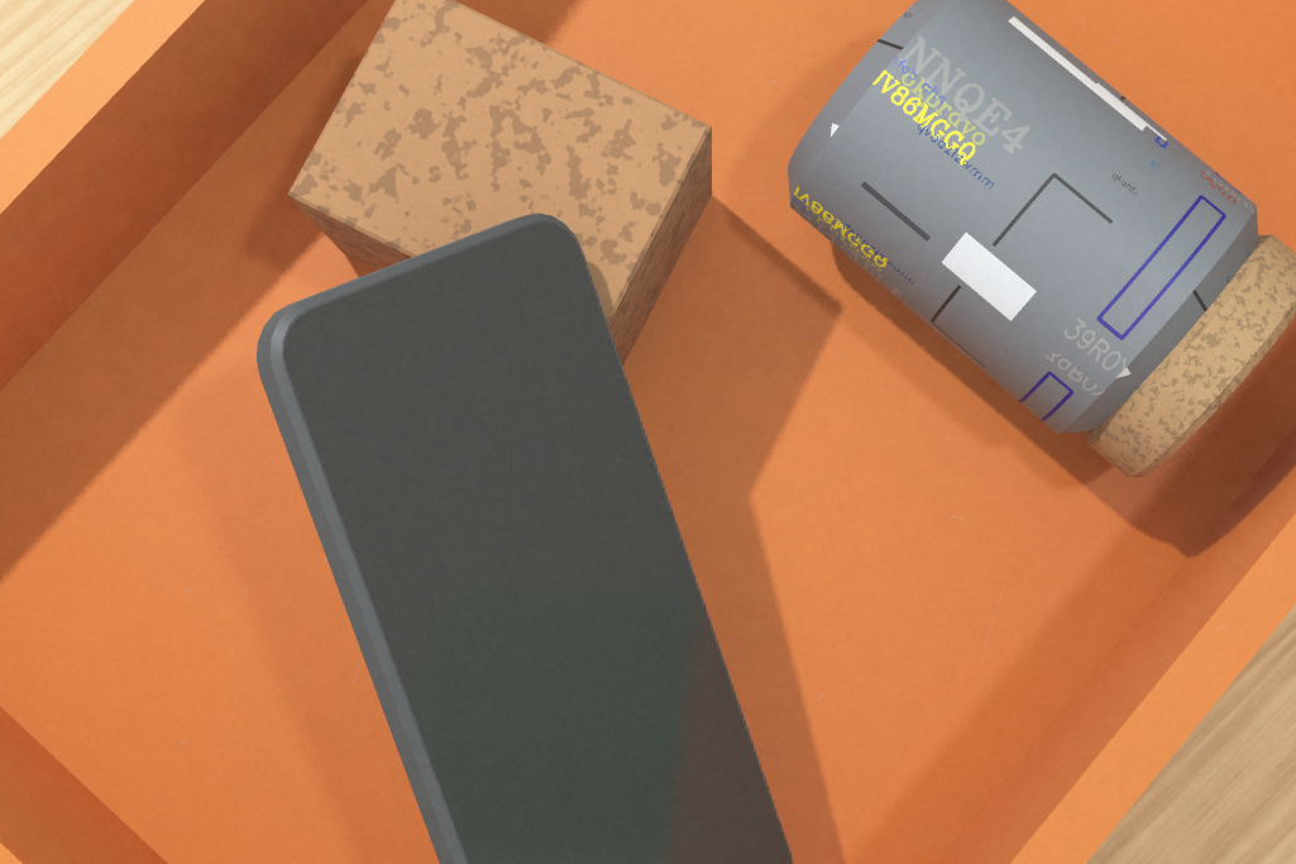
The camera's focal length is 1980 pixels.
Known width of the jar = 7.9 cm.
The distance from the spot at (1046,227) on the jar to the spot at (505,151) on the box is 14 cm.
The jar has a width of 7.9 cm.
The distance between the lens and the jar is 50.6 cm.
